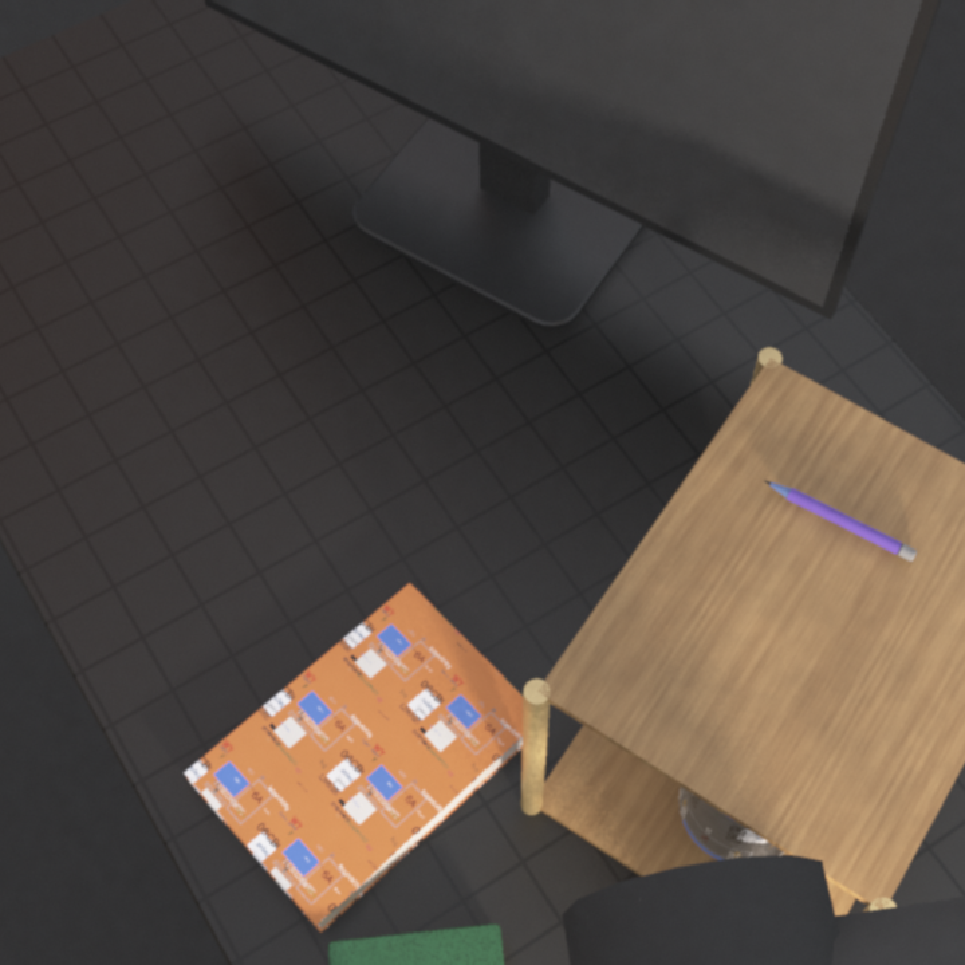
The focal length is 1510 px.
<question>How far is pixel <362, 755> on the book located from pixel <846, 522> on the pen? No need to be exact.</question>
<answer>roughly 0.38 meters</answer>
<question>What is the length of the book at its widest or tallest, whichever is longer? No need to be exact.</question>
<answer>roughly 0.21 meters</answer>
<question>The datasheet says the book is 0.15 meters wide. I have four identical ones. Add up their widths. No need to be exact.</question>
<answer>0.6 meters</answer>
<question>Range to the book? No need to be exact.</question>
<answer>roughly 1.08 meters</answer>
